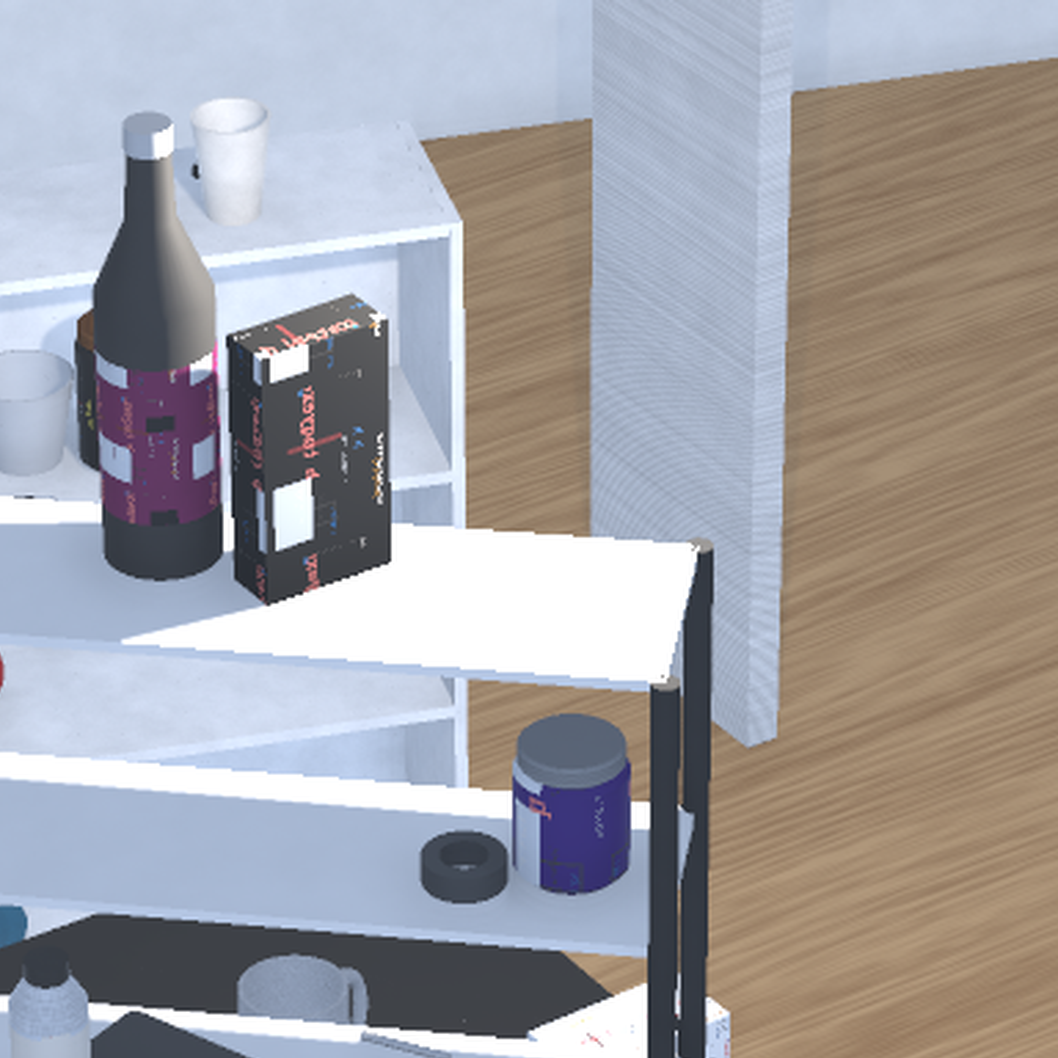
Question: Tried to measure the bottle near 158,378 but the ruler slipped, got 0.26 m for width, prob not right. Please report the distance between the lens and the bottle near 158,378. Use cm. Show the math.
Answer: Physical span ≈ 7.5 cm
Endpoints: (94, 349), (215, 344)
Span in the image = √((215 − 94)² + (349 − 344)²) = 121 px
Focal length ≈ 6390 px
Distance = focal length × physical span / span in the image = 6390 × 7.5 / 121 = 396.1 cm
